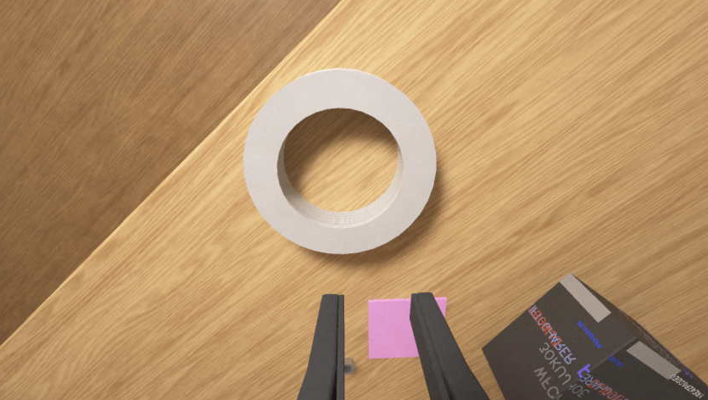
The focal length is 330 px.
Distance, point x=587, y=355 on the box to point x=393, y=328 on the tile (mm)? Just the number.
136
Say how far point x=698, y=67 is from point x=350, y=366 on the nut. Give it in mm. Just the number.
324
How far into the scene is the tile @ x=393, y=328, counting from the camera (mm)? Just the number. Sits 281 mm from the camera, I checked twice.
281
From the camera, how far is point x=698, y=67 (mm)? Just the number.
206
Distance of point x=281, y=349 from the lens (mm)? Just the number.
291
